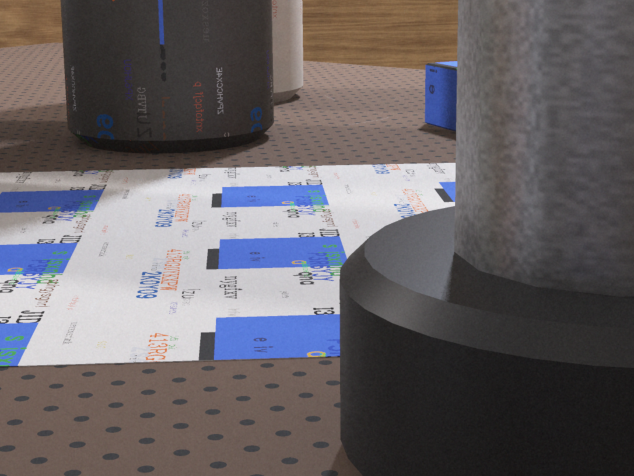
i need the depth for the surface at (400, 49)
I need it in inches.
112

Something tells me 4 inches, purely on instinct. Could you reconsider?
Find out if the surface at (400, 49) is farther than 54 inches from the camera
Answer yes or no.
yes

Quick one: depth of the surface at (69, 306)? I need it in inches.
12

